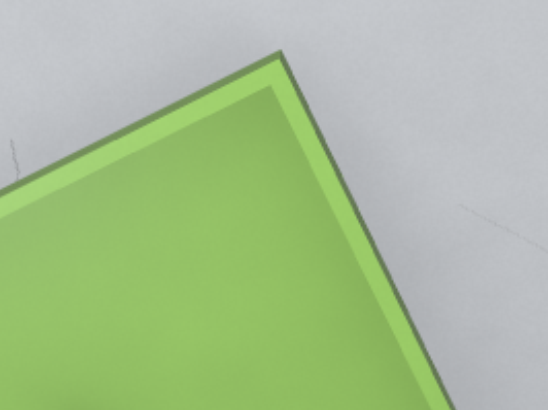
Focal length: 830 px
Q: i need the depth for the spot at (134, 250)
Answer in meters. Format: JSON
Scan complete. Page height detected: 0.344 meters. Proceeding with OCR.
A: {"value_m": 0.16}
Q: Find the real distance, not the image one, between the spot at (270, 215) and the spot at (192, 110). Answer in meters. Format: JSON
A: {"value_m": 0.029}
